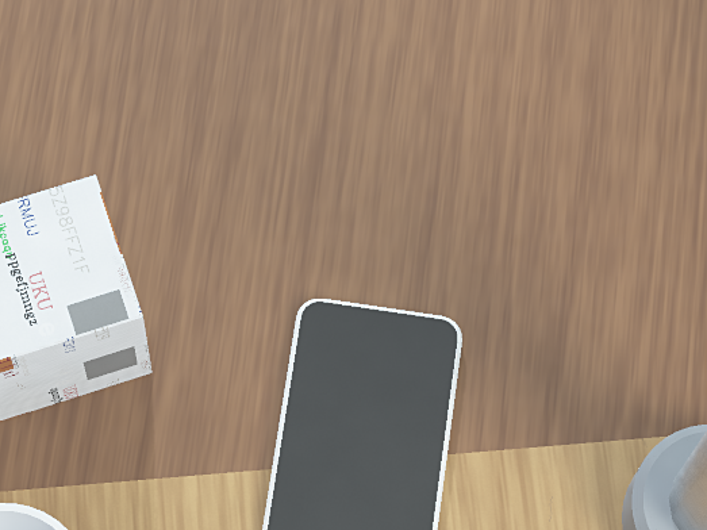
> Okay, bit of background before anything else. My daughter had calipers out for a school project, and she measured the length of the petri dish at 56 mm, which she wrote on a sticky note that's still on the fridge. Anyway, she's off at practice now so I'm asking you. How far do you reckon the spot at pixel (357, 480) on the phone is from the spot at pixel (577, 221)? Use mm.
155 mm
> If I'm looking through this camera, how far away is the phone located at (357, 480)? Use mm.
929 mm
